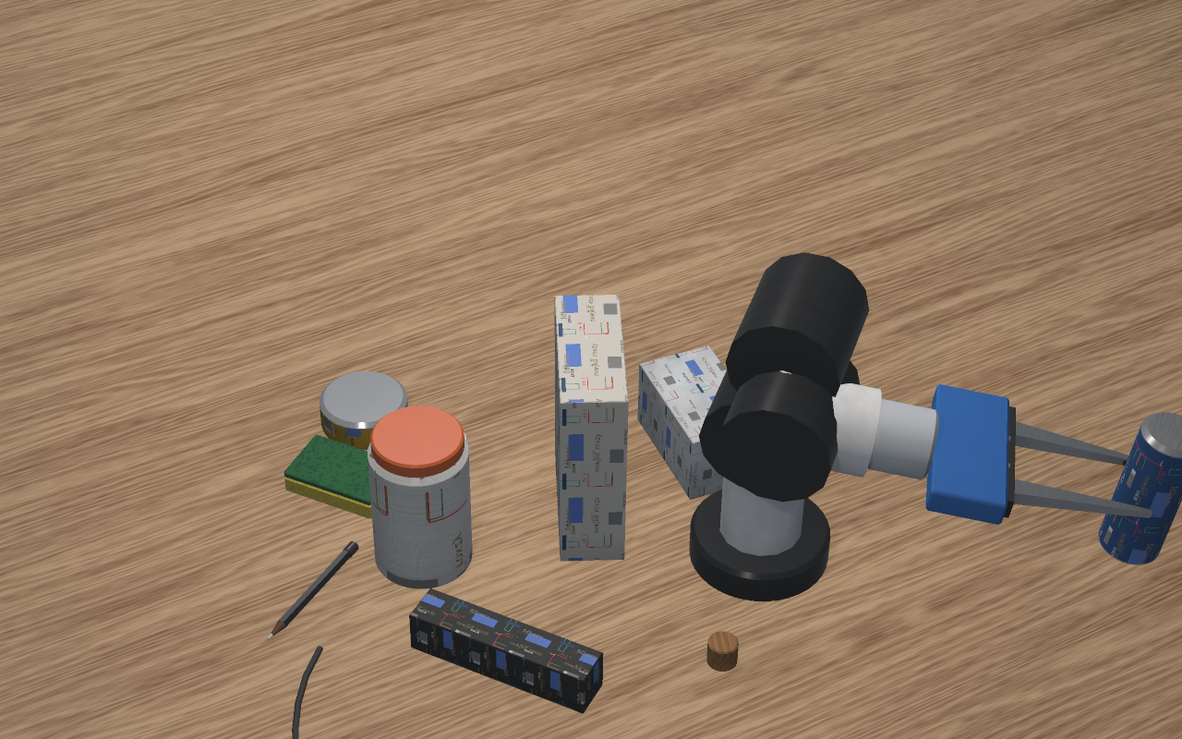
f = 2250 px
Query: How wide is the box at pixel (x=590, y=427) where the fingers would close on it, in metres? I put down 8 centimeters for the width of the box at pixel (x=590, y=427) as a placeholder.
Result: 0.06 m
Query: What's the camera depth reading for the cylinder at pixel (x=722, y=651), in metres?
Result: 1.94 m
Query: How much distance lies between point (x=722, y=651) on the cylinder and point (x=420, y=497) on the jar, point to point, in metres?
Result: 0.29 m
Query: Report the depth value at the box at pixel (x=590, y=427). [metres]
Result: 1.96 m
